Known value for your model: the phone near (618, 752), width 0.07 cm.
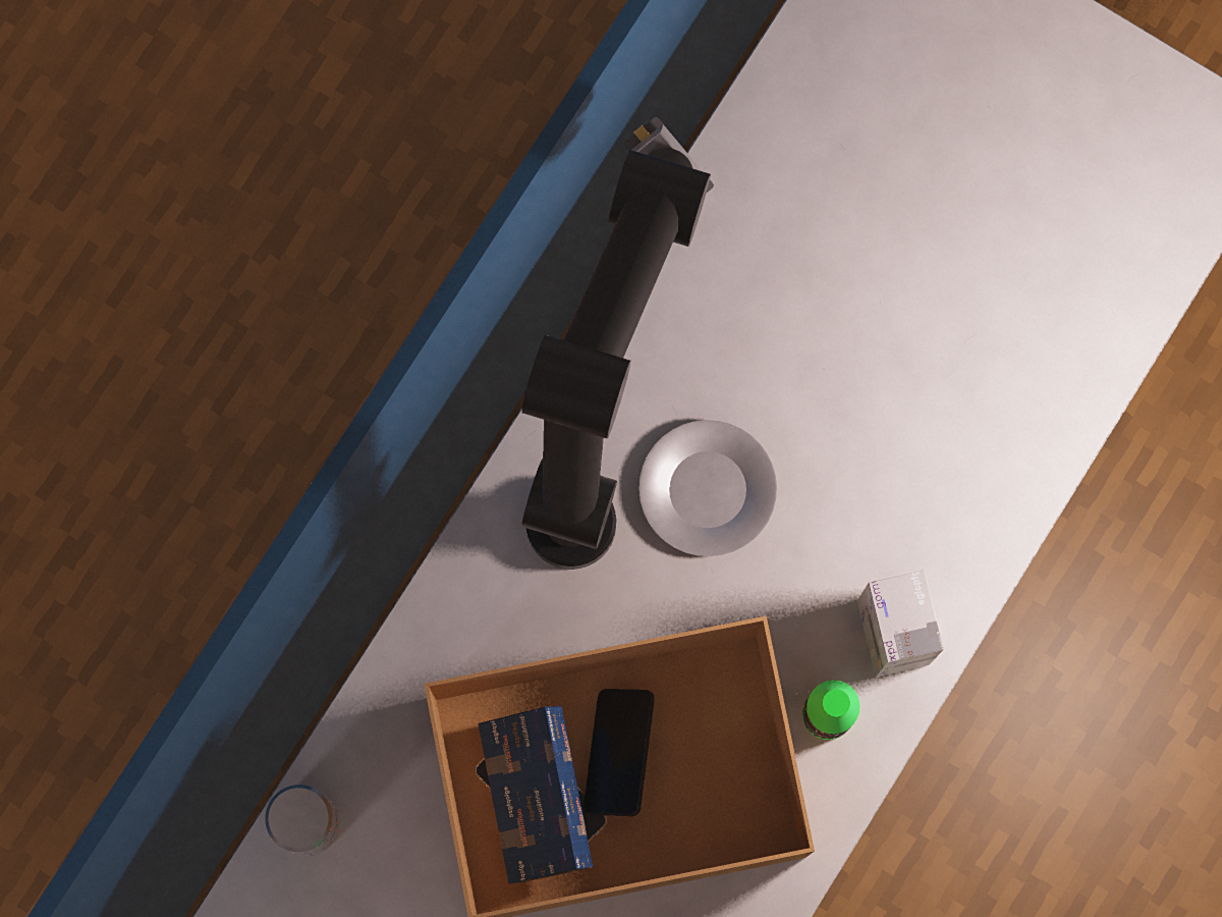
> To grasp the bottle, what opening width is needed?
Around 0.06 m.
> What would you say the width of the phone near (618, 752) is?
0.07 cm can't be right. It looks like about 0.07 m.
